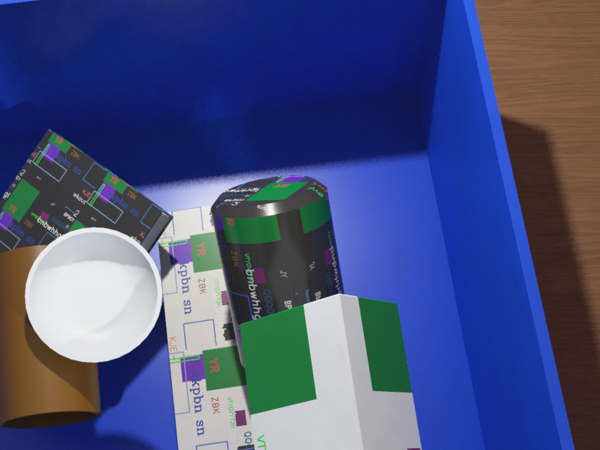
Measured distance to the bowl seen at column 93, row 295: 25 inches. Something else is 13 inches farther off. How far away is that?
38 inches

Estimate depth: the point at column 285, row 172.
32 inches

